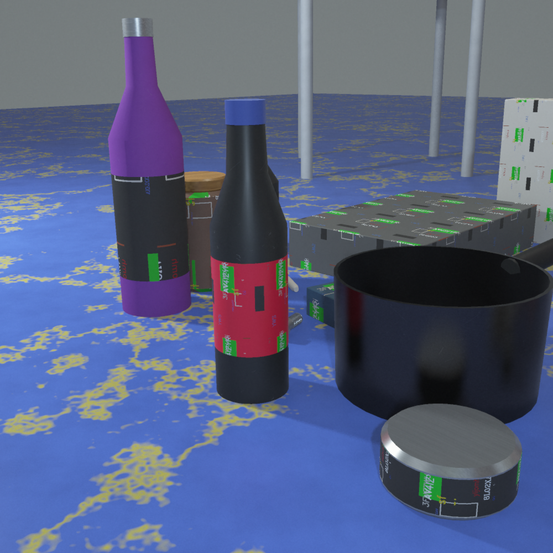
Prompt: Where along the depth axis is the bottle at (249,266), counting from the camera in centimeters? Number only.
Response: 50

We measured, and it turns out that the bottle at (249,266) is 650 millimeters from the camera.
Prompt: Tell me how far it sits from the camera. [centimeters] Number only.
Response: 65

